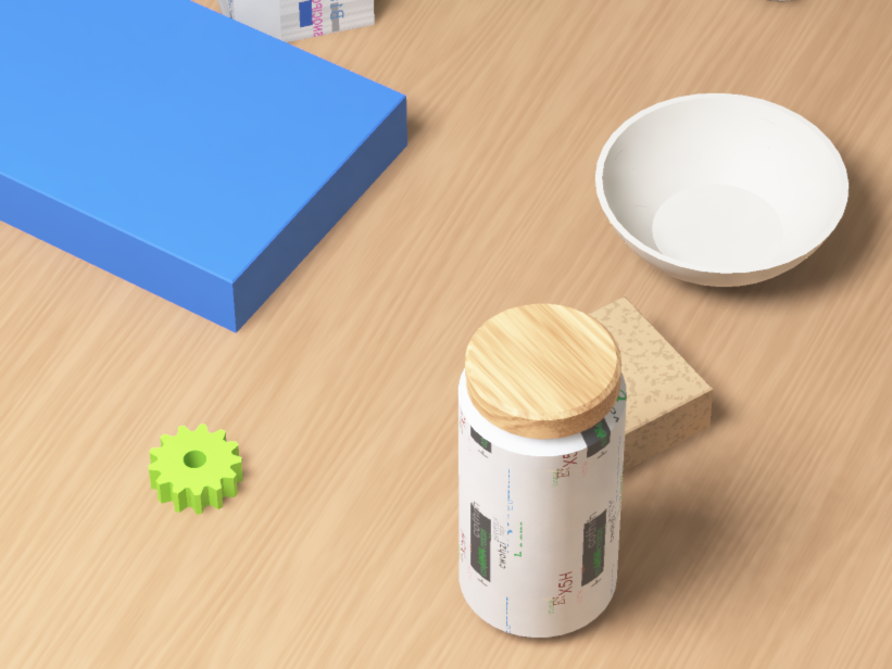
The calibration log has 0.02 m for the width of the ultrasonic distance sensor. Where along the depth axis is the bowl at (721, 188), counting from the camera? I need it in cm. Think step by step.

True span ≈ 11.2 cm
Endpoints: (597, 190), (847, 190)
Span in the image = 847 - 597 = 250 px
Focal length ≈ 3360 px
Distance from the camera = focal length * true span / span in the image = 3360 * 11.2 / 250 = 150.5 cm
